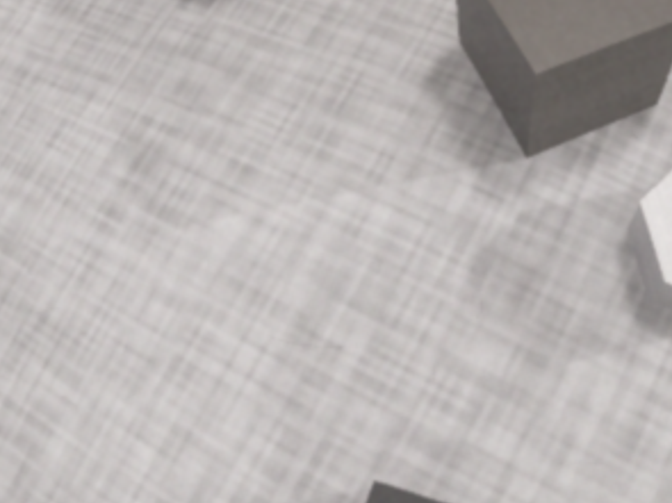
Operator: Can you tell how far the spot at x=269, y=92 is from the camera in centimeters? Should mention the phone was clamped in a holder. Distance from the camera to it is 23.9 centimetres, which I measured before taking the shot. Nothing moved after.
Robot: 23.9 centimetres
